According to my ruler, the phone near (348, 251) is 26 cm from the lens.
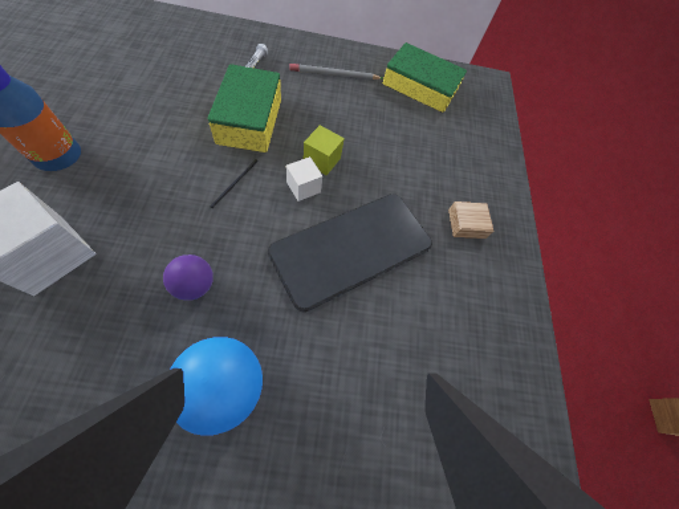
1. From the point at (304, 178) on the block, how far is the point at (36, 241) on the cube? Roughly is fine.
approx. 18 cm
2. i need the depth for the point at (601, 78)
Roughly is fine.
approx. 166 cm
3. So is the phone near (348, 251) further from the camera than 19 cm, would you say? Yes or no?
yes
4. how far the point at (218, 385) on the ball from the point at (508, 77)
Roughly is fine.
approx. 45 cm
